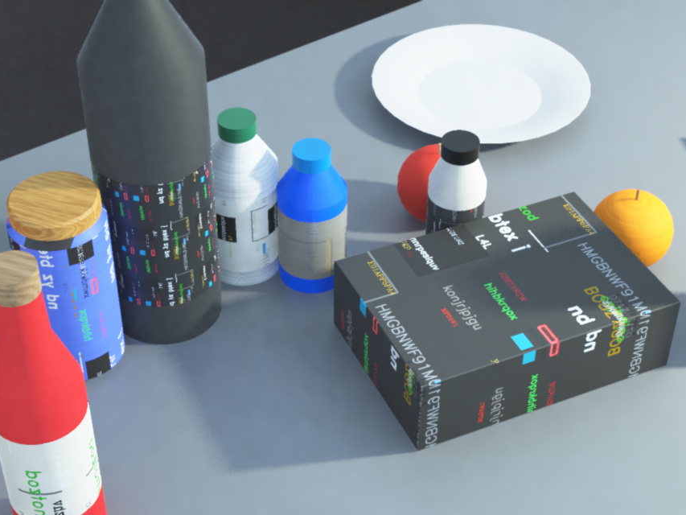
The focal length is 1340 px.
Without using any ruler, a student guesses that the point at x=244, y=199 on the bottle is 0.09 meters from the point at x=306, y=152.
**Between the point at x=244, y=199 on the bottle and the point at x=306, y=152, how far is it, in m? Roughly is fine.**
0.06 meters

